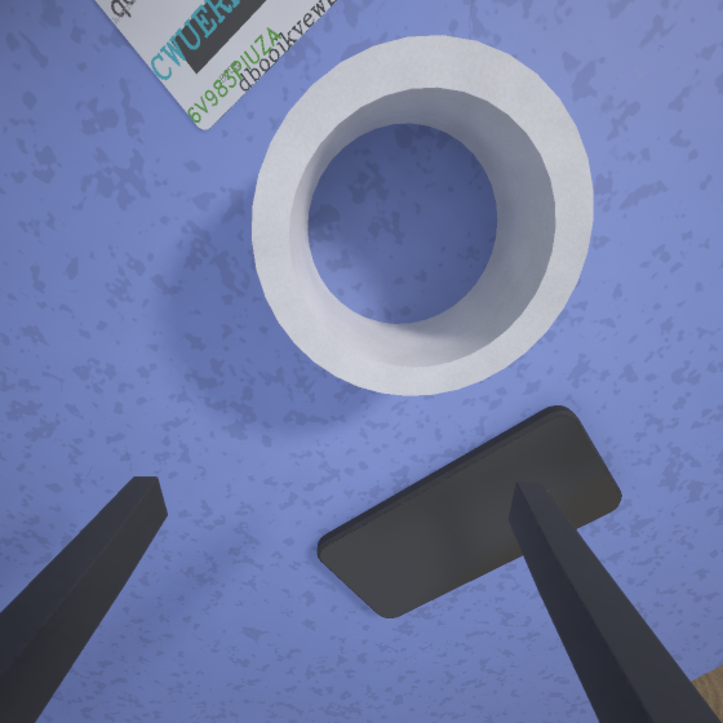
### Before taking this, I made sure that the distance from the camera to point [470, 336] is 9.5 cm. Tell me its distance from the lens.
9.5 cm

